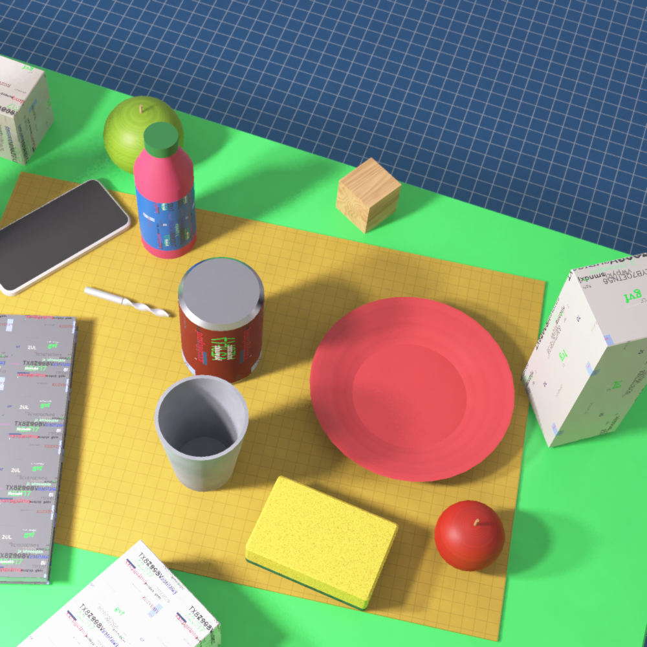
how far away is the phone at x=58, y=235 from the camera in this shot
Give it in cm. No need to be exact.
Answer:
Approximately 116 cm.
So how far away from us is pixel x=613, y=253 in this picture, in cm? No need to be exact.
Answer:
Estimated at 121 cm.
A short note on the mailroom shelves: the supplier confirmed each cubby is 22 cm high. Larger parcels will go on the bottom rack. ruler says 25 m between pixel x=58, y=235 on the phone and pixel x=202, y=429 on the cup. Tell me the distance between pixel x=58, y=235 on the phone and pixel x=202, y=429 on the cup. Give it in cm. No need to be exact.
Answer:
Roughly 25 cm. The 25 m figure must have the wrong number or unit.
